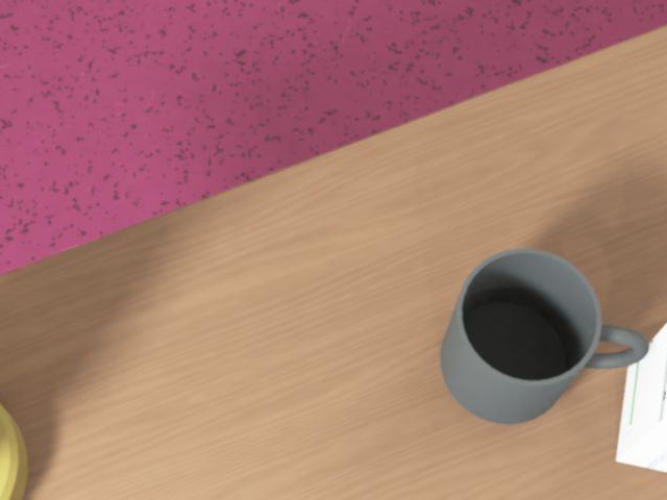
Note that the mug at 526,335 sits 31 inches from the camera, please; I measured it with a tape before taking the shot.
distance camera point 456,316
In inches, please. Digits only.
27.5
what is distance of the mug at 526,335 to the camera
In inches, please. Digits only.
31
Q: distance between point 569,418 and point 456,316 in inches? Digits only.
5.1
